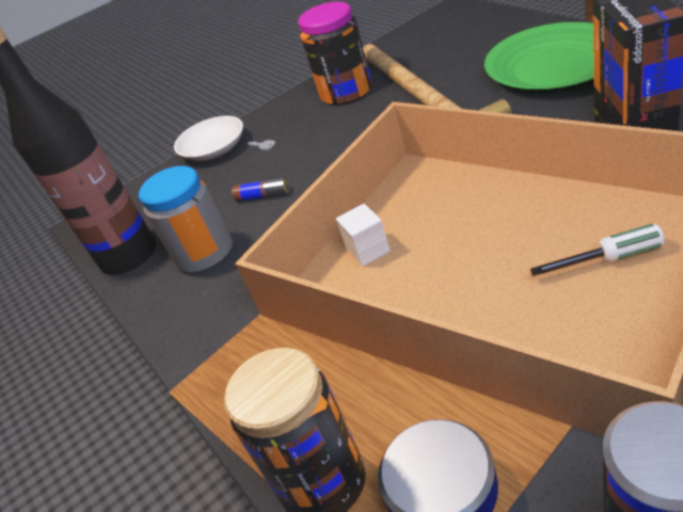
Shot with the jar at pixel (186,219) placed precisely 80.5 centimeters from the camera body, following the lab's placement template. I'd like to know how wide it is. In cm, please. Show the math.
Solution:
Depth: about 80.5 cm (given)
Edges: (156, 234), (215, 204)
Size in the image = sqrt((215 - 156)^2 + (234 - 204)^2) = 66 px
Focal length: about 660 px
Real size = depth * size in the image / focal length = 80.5 * 66 / 660 = 8.1 cm
